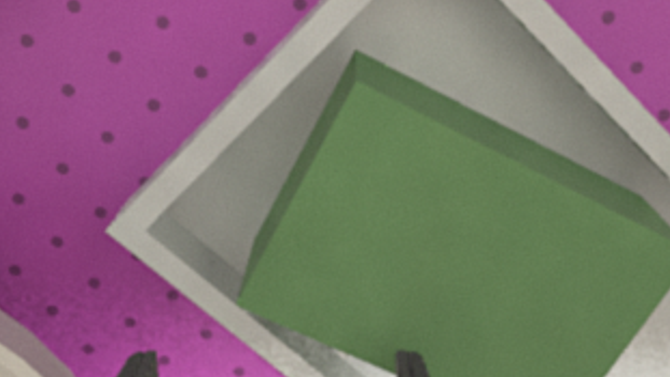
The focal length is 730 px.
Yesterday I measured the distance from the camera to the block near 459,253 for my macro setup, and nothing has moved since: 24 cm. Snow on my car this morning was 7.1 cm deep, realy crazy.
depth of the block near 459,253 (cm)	24
